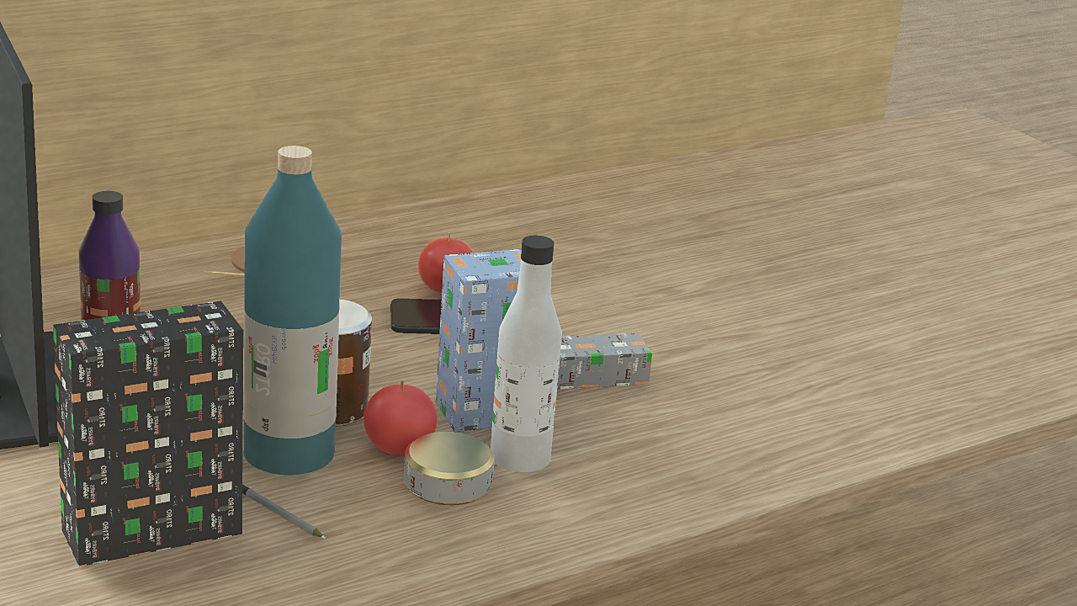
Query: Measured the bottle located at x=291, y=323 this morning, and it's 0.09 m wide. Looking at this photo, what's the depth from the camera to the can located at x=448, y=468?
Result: approx. 1.77 m
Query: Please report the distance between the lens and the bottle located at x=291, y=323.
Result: approx. 1.73 m
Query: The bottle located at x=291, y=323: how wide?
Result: 0.09 m
